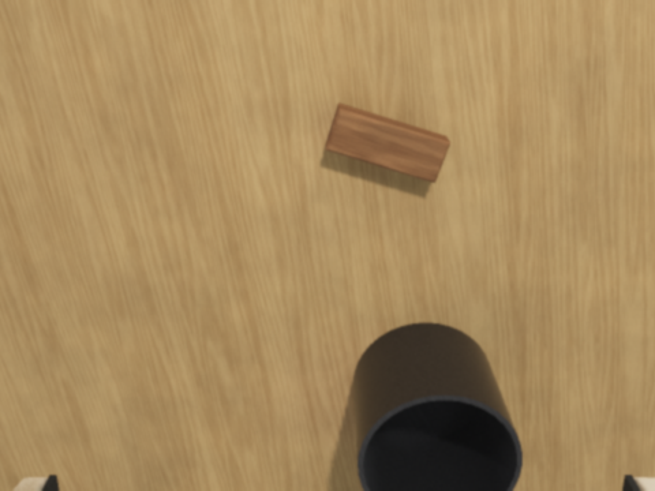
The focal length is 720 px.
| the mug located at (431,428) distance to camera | 482 mm. |
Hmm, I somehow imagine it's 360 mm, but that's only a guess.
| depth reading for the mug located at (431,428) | 482 mm. |
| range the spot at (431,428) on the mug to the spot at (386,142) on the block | 202 mm. |
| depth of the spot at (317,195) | 425 mm. |
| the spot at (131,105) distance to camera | 404 mm. |
